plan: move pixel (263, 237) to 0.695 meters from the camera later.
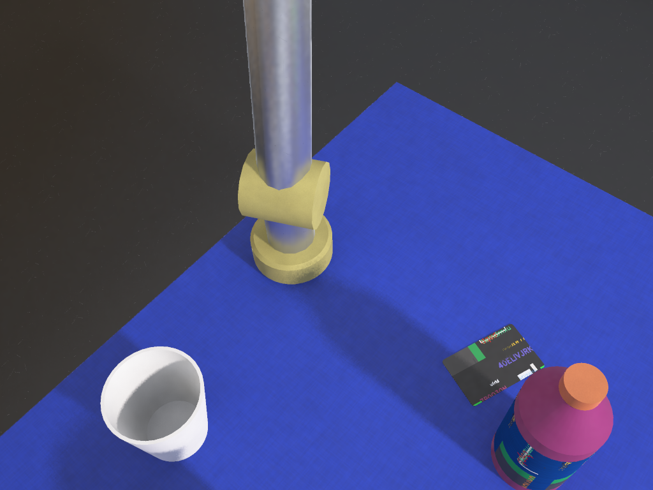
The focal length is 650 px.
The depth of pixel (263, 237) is 0.689 meters.
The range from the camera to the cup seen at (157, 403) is 0.612 meters.
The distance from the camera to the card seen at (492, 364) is 0.637 meters.
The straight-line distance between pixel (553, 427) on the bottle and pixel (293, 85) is 0.325 meters.
